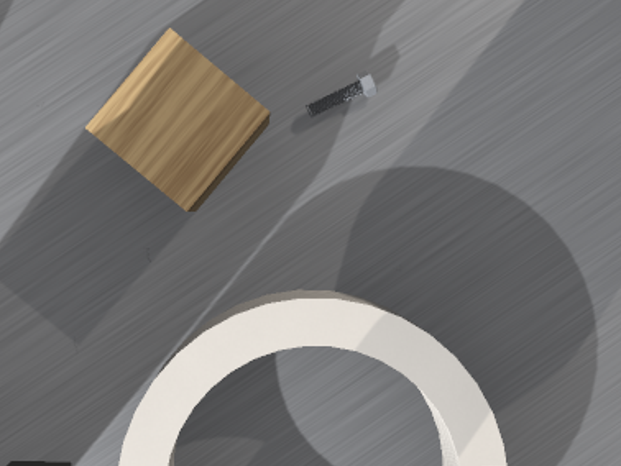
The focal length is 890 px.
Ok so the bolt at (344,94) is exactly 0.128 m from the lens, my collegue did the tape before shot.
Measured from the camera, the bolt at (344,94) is 0.128 m away.
